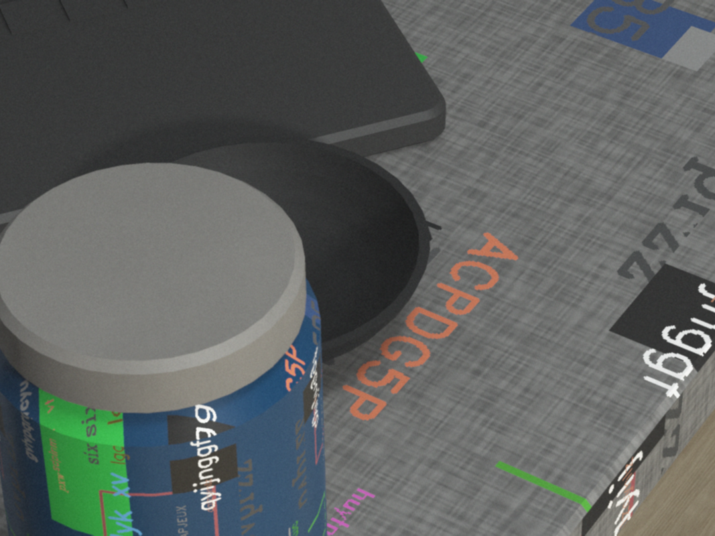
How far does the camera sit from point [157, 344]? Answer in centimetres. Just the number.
56.4
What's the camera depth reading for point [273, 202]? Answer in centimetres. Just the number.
59.9
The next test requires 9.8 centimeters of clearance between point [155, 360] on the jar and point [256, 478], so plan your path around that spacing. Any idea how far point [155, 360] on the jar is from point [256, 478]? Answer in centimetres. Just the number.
4.2
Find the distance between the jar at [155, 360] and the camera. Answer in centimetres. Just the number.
56.1
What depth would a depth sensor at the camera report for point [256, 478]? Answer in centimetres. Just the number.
58.8
